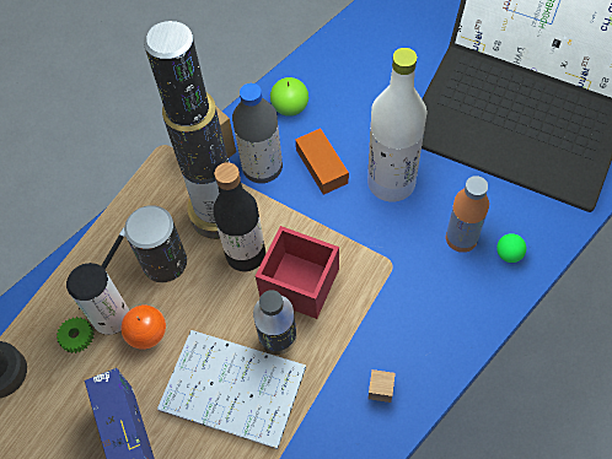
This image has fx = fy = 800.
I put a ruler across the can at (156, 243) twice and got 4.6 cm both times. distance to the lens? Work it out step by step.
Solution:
Real size = 4.6 cm (from the question)
Edges: (135, 254), (178, 233)
Size in pixels = sqrt((178 - 135)**2 + (254 - 233)**2) = 48 px
Distance = focal length * real size / size in pixels = 800 * 4.6 / 48 = 76.7 cm
